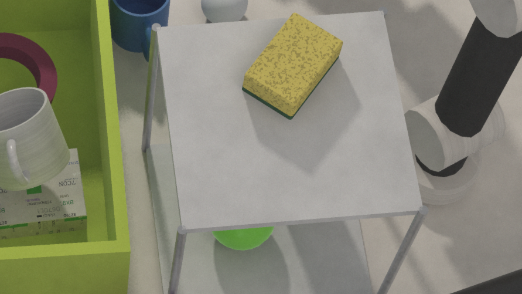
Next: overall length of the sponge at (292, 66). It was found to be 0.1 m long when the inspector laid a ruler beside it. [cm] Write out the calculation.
True size = 10.0 cm (your figure)
Answer: 10.0 cm
